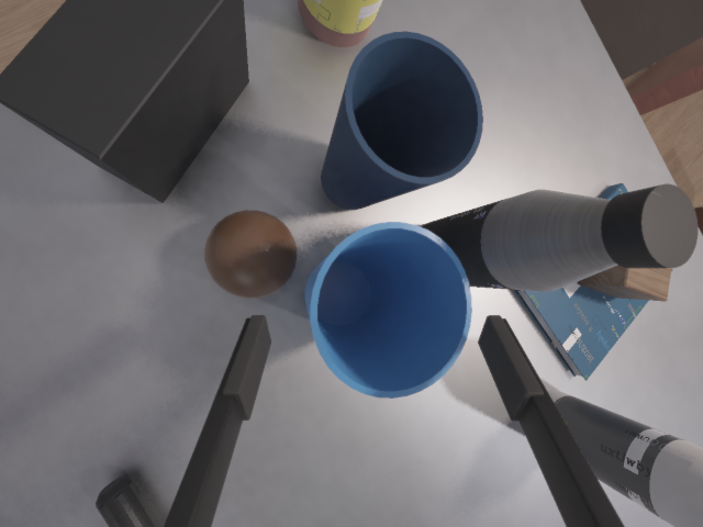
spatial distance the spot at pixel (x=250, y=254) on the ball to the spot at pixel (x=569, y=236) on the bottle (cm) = 15.3
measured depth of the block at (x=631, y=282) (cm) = 25.8
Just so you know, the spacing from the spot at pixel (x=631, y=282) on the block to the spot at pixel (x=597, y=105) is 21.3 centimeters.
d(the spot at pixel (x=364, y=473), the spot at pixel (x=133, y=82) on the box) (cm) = 30.8
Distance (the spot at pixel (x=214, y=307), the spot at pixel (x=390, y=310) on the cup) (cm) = 13.2
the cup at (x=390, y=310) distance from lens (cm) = 22.5
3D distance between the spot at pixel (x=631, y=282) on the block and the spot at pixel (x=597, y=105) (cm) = 21.3
